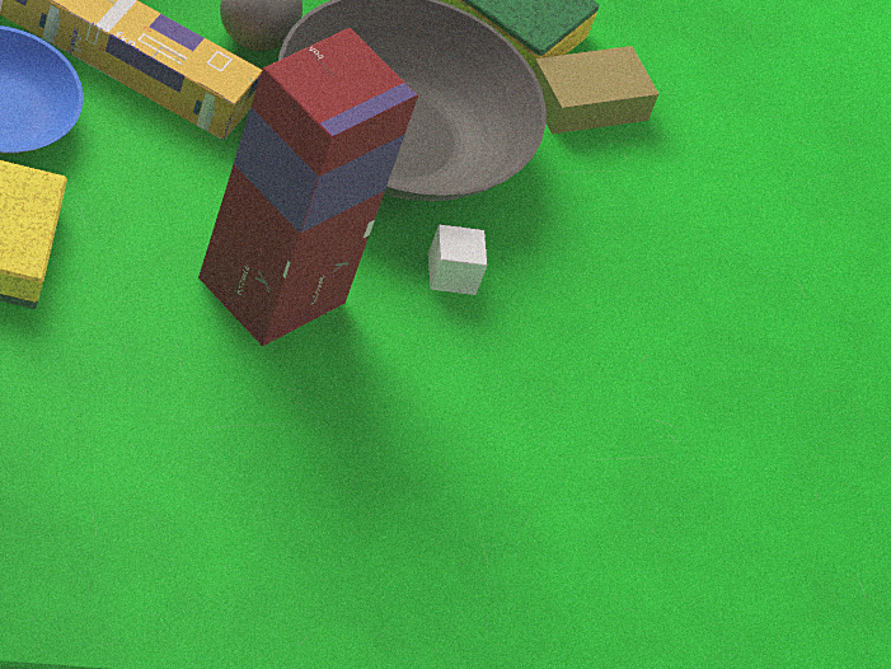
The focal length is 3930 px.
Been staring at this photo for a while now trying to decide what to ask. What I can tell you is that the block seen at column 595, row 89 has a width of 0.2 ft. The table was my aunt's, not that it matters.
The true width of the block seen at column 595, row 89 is 0.2 ft.
